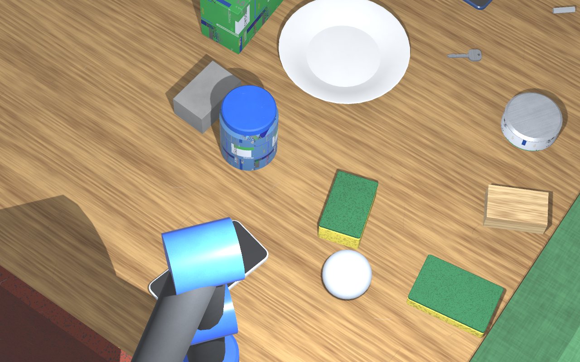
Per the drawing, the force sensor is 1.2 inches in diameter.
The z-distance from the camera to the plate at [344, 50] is 71.1 inches.
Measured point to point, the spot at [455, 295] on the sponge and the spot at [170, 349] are 20.6 inches apart.
